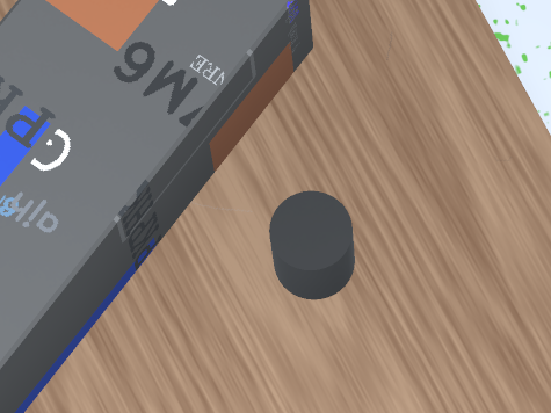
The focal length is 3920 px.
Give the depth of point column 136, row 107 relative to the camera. 77.6 centimeters
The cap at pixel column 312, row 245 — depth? 78.4 centimeters
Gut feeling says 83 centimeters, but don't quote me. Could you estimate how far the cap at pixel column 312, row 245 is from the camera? 78.4 centimeters
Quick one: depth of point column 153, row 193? 78 centimeters
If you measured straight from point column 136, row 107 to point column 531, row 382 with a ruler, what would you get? 9.9 centimeters
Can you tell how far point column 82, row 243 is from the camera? 76.8 centimeters
